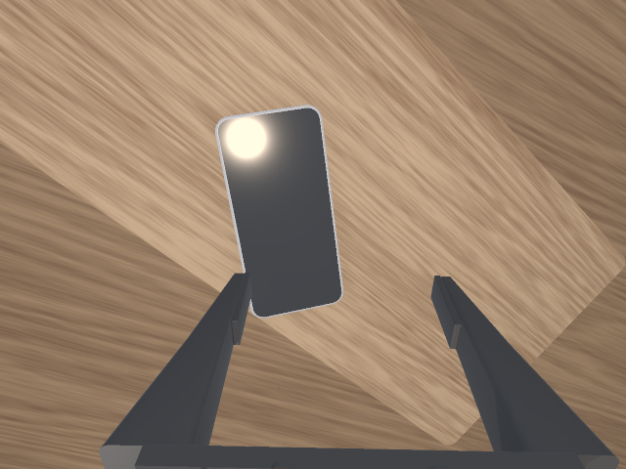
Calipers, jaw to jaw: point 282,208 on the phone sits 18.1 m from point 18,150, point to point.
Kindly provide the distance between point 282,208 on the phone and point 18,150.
18.1 m can't be right. It looks like about 18.1 centimetres.
